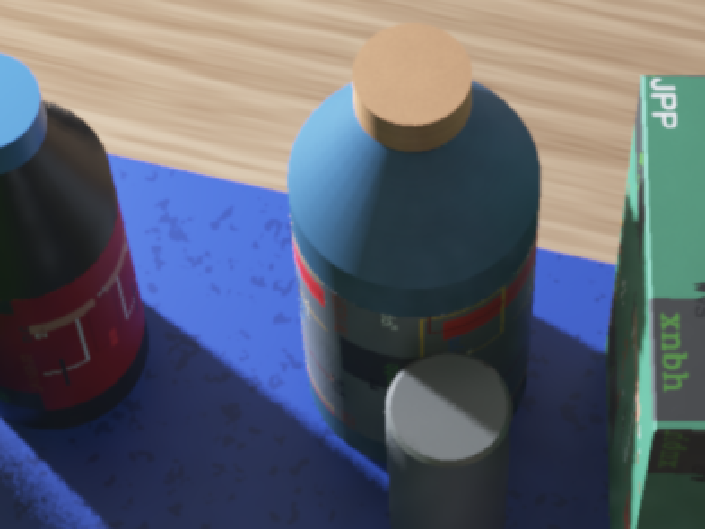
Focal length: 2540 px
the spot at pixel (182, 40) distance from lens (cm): 158
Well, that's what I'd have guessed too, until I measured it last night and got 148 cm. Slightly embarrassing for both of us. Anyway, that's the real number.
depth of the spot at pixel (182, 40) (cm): 148
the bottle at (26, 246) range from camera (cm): 64
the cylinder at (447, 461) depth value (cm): 64
